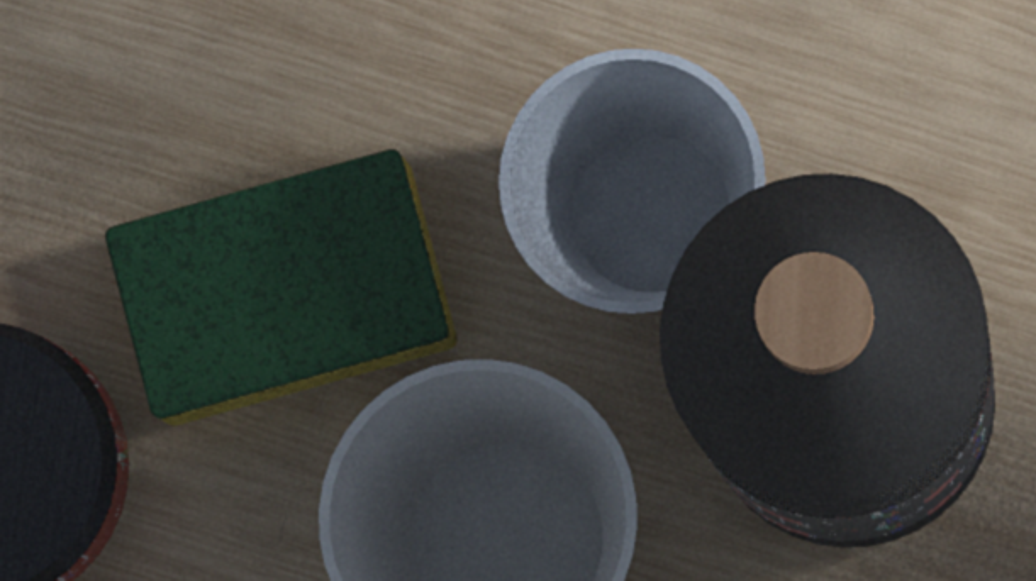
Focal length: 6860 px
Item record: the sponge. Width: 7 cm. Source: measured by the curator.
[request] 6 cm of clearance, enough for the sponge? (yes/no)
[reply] No.
